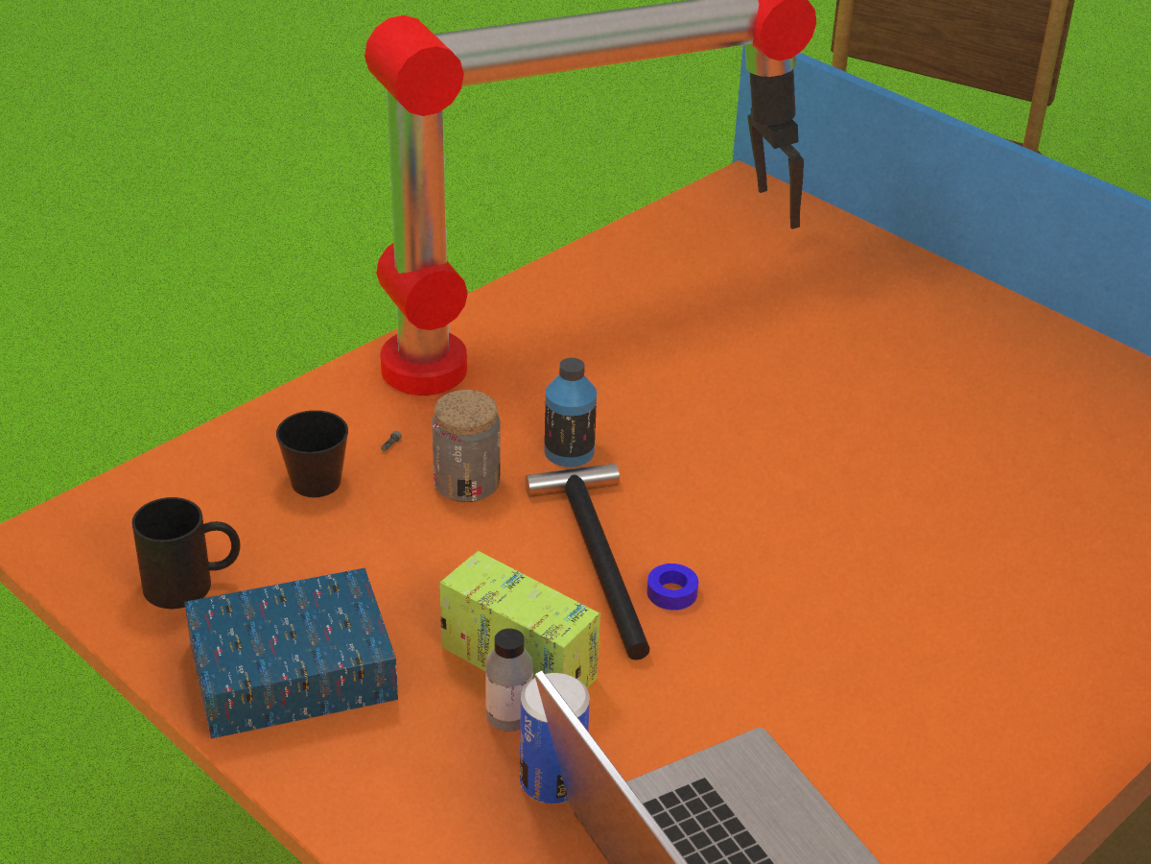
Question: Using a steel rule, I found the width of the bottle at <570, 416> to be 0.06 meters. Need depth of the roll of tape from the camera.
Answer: approximately 1.98 meters

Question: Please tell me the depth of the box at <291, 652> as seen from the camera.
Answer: approximately 1.83 meters

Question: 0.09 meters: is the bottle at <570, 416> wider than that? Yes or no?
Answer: no

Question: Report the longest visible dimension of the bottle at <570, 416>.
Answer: approximately 0.14 meters

